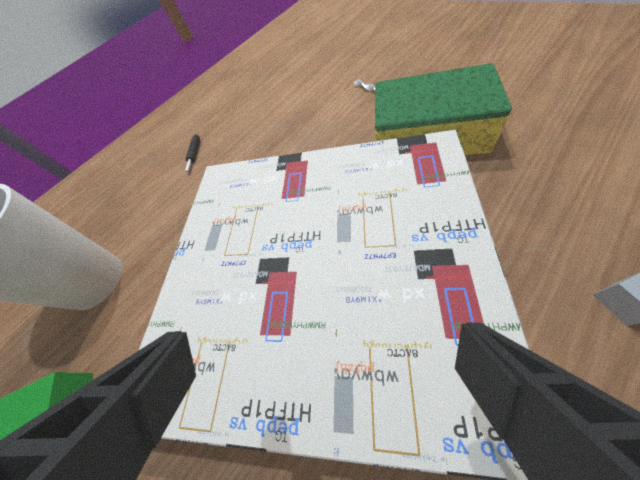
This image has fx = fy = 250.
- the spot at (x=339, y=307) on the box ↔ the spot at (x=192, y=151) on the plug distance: 25.7 cm.
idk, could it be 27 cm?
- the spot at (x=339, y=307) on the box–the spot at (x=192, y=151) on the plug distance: 25.7 cm.
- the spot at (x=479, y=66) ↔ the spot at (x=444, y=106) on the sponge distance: 5.4 cm.
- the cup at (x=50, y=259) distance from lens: 17.3 cm.
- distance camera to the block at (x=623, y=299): 12.6 cm.
